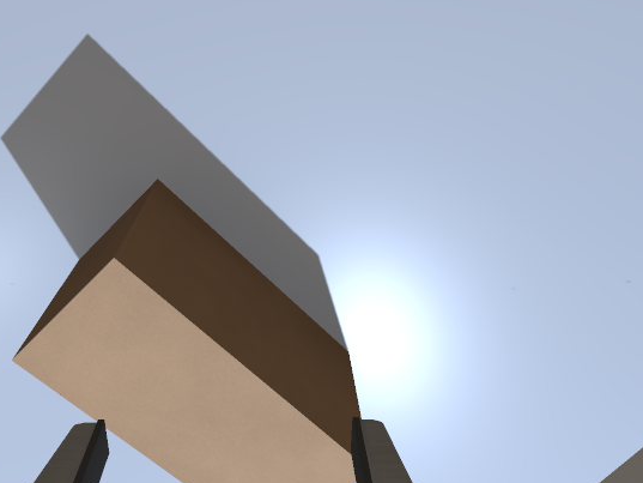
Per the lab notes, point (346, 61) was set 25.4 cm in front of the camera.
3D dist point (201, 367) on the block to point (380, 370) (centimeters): 12.6
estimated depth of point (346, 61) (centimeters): 25.4
